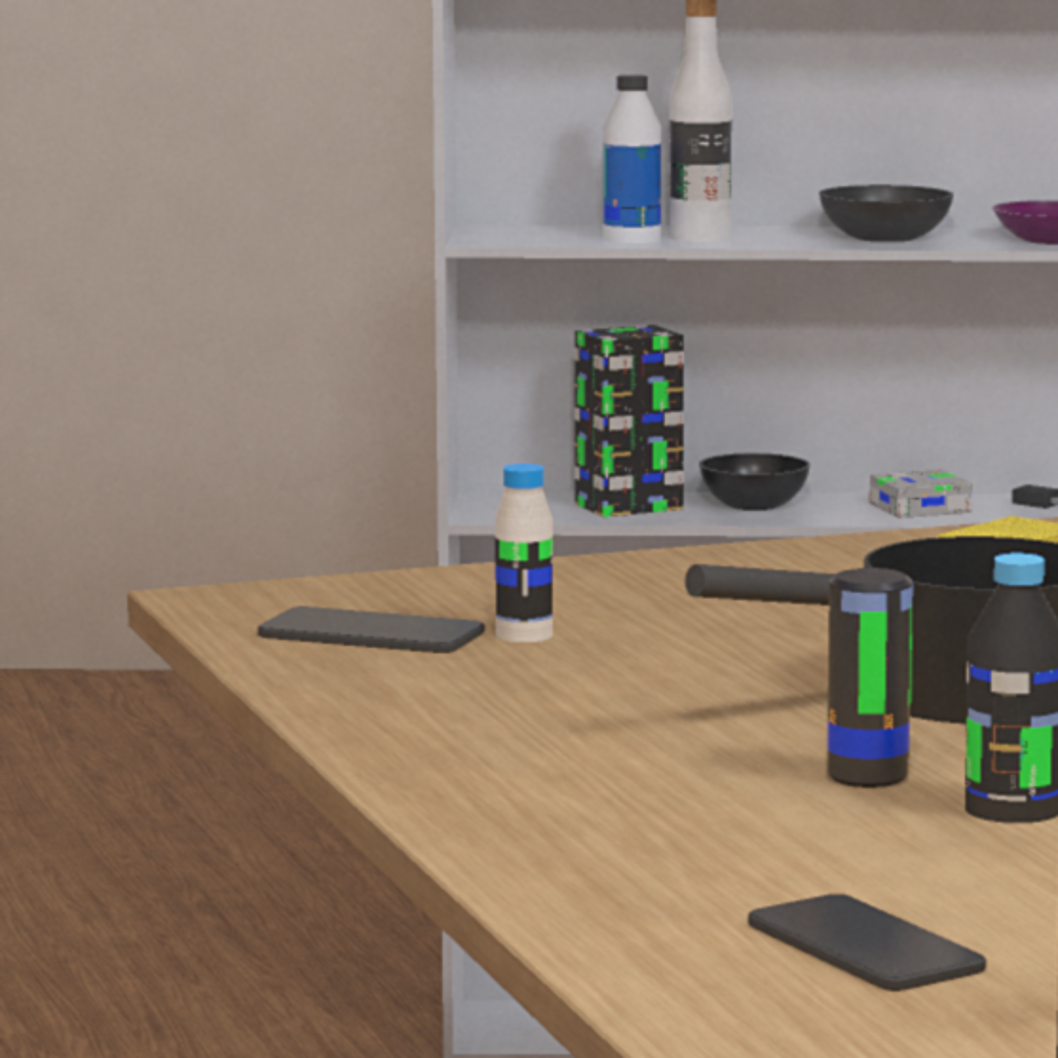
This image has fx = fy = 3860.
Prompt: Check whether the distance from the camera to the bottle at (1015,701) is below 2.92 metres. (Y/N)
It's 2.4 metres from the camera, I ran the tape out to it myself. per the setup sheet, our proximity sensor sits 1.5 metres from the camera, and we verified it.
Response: Y

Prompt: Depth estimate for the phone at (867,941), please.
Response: 2.16 metres

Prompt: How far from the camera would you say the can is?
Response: 2.47 metres

